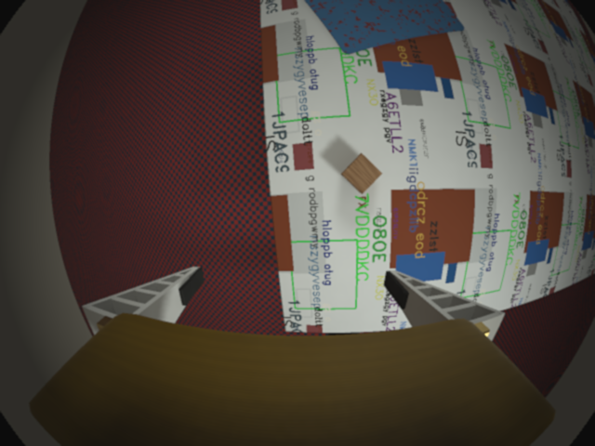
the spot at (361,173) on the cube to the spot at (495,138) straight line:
0.264 m
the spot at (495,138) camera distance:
0.241 m
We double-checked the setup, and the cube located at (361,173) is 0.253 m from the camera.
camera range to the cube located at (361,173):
0.253 m
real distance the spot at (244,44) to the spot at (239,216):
1.168 m
